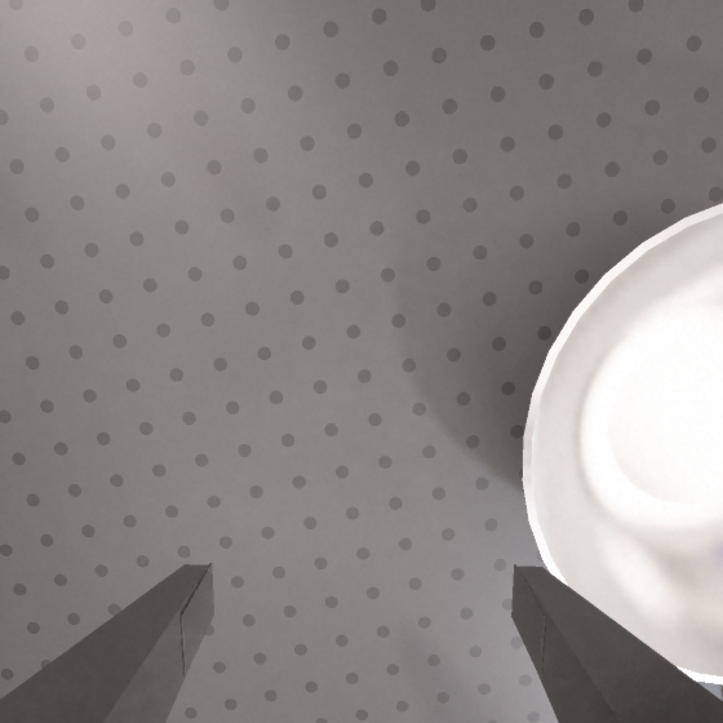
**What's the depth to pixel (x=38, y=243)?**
Depth: 0.198 m.

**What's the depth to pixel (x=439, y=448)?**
Its depth is about 0.208 m.

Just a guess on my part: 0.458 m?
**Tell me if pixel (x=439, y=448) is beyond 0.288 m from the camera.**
No

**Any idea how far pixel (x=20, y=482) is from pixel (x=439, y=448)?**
Estimated: 0.193 m.

